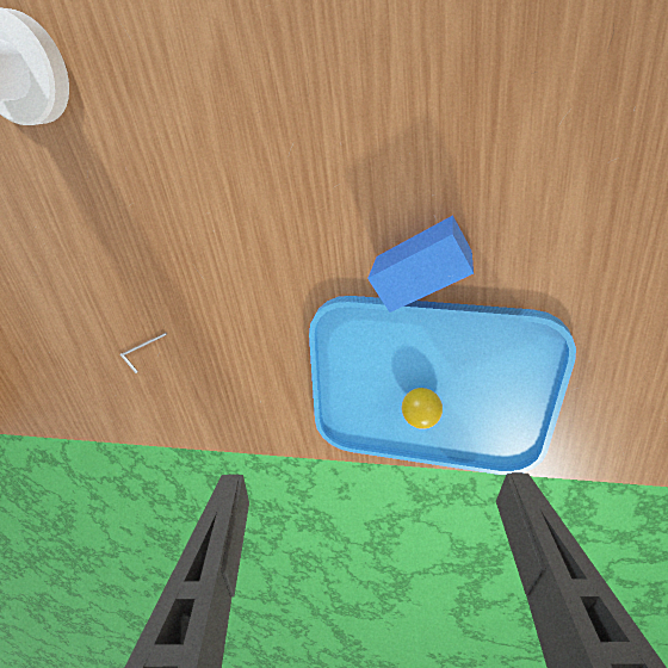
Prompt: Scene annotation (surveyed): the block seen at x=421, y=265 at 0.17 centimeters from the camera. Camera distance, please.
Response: Roughly 35.8 centimeters. The 0.17 centimeters figure must have the wrong number or unit.

